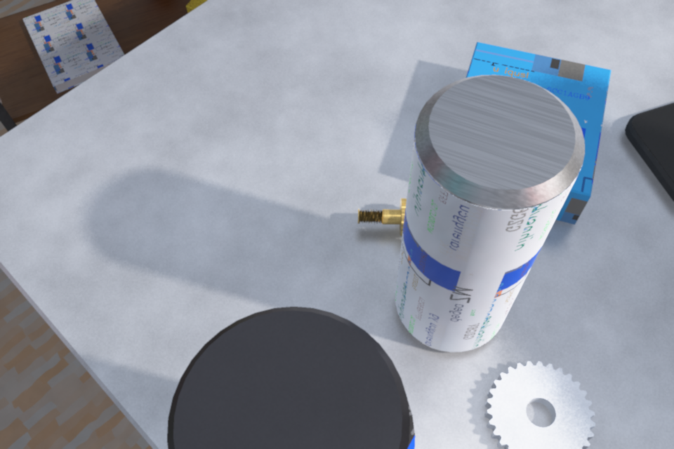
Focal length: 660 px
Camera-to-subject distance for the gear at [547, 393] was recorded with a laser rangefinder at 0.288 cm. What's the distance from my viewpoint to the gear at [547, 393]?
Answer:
I think there's been a mix-up: it looks like 0.288 meters, not 0.288 cm.
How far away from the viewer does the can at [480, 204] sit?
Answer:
0.195 meters.
